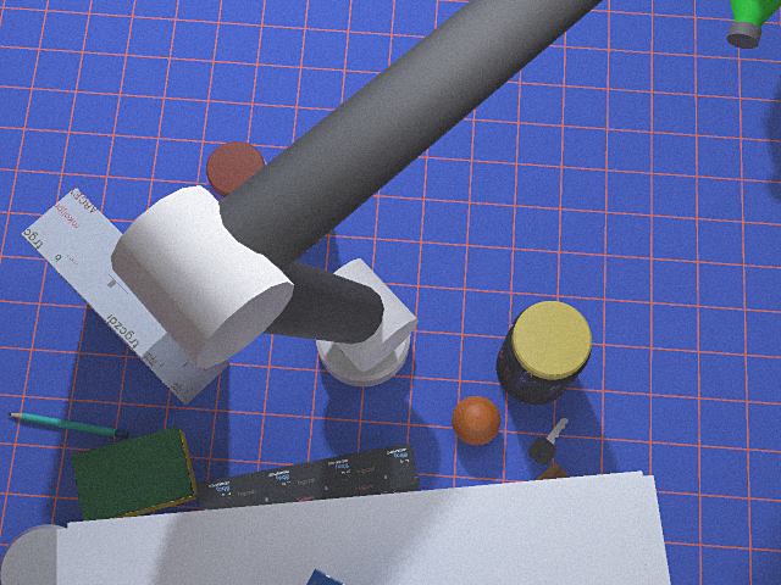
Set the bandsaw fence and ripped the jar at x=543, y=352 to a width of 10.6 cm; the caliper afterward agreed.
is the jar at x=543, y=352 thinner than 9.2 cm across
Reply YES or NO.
NO
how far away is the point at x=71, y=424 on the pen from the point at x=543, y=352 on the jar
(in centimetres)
65.4 cm
